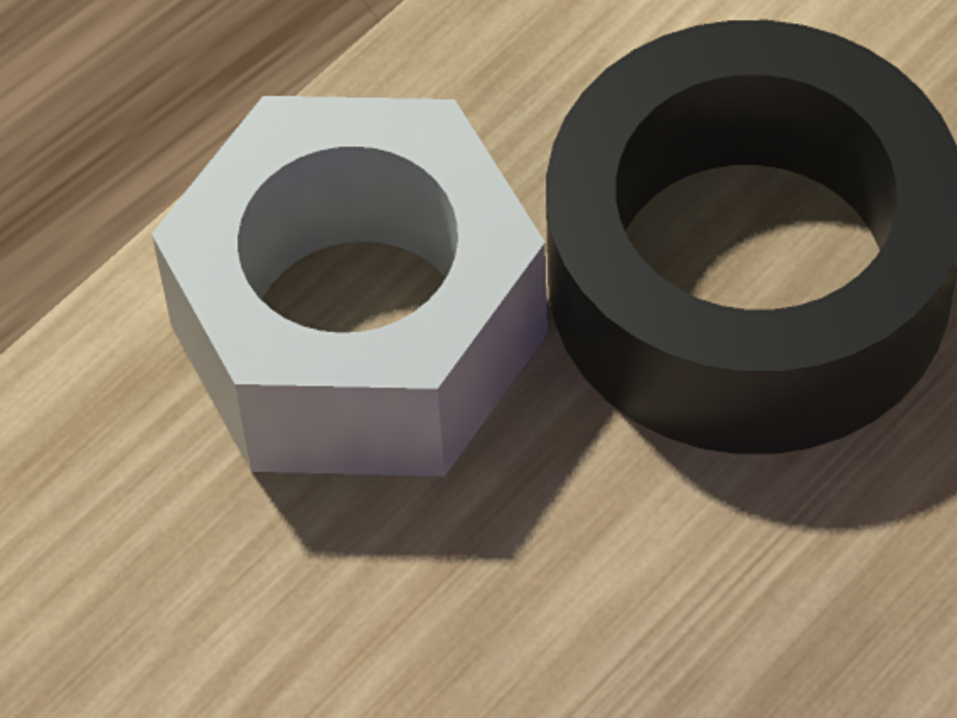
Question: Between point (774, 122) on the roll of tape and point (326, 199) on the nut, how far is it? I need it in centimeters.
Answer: about 5.4 cm

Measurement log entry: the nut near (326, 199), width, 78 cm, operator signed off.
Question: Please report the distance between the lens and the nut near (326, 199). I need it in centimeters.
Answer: about 38.2 cm

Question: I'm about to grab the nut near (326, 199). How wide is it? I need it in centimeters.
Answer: It looks closer to 4.3 cm, so I'd double-check that 78 cm.

